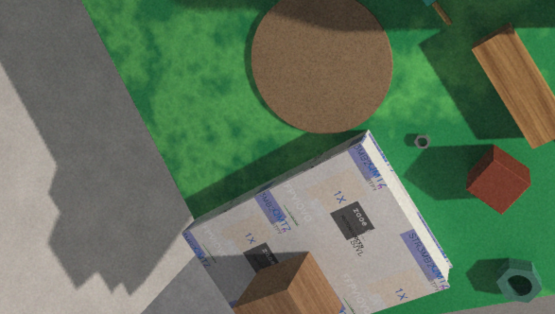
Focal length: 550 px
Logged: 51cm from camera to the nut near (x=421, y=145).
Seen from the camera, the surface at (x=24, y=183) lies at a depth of 87cm.
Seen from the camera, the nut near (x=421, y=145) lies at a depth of 51cm.
